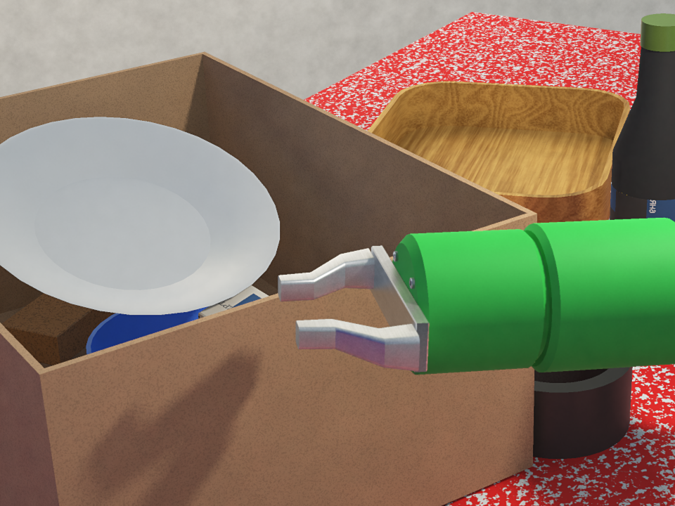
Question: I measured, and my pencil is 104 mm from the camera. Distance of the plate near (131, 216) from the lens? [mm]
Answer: Relative to the camera, the plate near (131, 216) sits at a depth of 964 mm.

